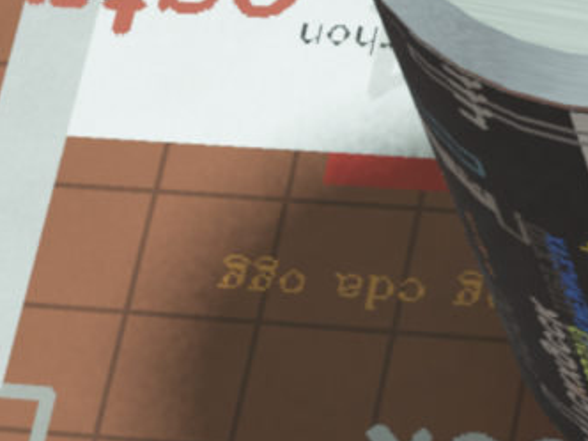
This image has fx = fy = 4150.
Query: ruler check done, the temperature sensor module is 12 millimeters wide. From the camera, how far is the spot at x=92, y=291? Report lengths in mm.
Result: About 565 millimeters.
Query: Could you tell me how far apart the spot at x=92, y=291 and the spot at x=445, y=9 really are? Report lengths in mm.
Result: About 134 millimeters.
